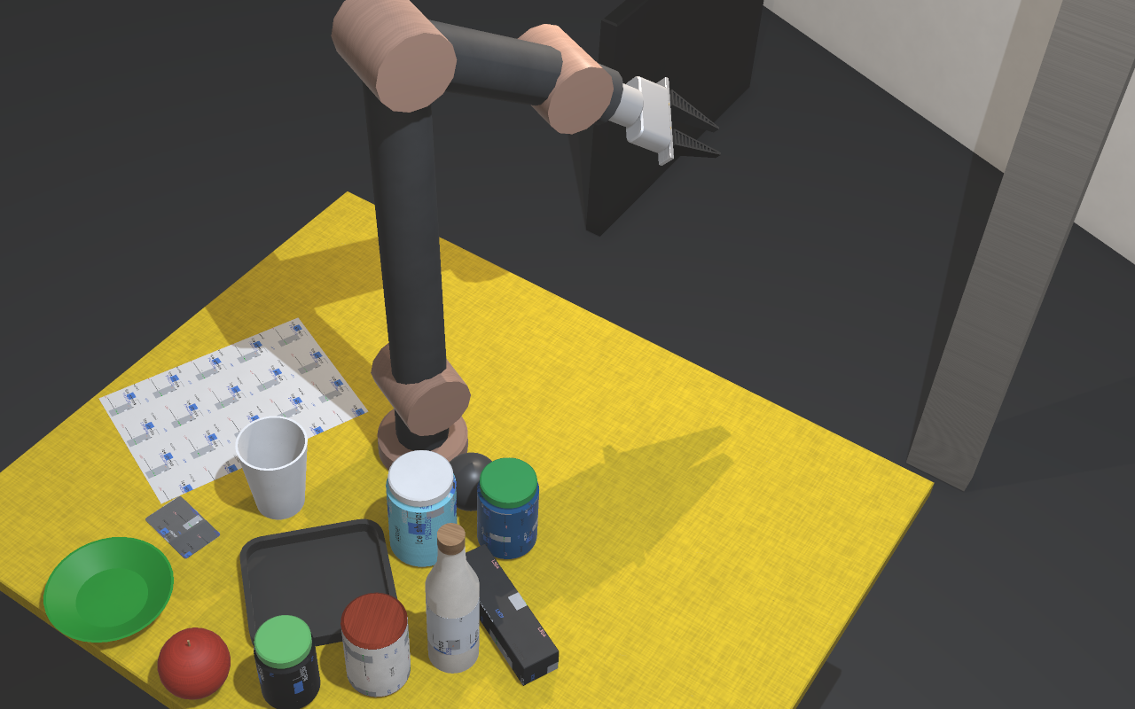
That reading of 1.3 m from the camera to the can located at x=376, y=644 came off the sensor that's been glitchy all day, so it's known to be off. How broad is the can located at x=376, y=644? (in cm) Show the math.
Depth ≈ 160.3 cm
Edge pixels: (343, 647), (408, 642)
Size in pixels = sqrt((408 - 343)^2 + (647 - 642)^2) = 65 px
Focal length ≈ 1450 px
Real size = depth * size in pixels / focal length = 160.3 * 65 / 1450 = 7.2 cm
